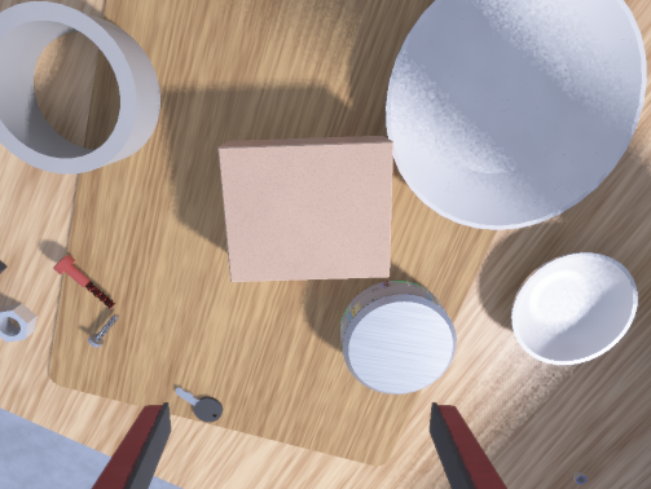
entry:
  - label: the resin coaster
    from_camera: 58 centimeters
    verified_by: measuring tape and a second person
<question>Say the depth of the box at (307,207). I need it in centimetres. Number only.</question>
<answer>30</answer>
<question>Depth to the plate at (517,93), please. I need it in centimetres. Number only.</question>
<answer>32.4</answer>
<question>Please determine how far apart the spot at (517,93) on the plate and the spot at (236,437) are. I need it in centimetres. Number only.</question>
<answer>35.5</answer>
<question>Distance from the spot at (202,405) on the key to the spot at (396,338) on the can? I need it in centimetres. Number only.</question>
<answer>17.8</answer>
